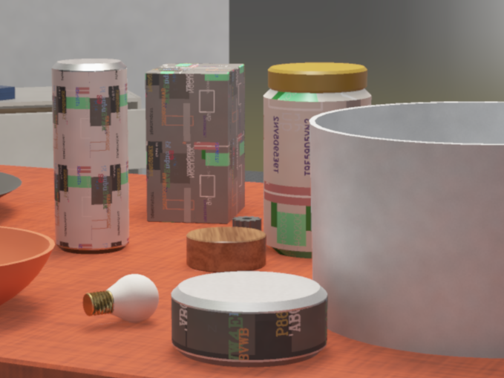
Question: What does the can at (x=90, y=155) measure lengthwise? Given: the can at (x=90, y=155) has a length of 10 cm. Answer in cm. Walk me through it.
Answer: True size = 10.0 cm (given)
Answer: 10.0 cm
